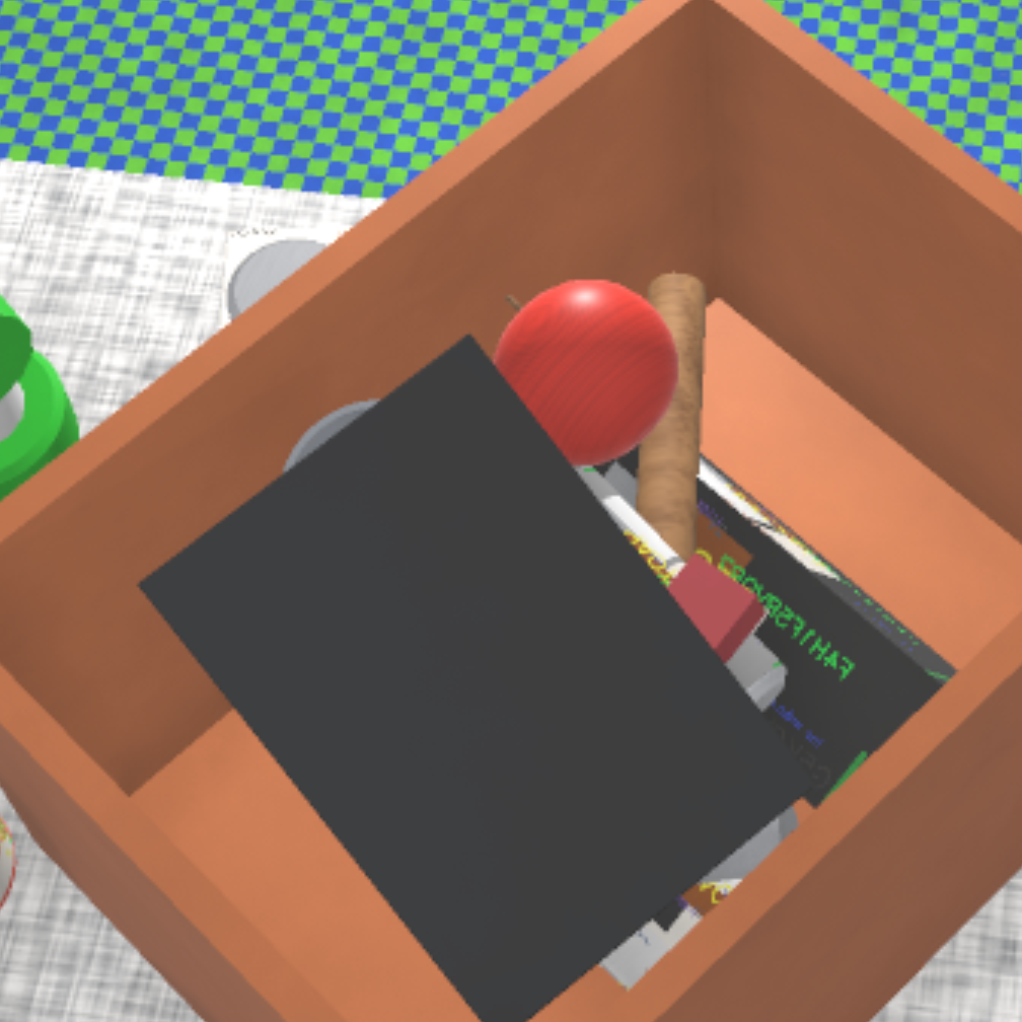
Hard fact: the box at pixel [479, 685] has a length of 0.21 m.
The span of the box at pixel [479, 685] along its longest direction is 0.21 m.
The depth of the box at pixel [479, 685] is 0.987 m.
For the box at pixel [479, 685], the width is 0.148 m.
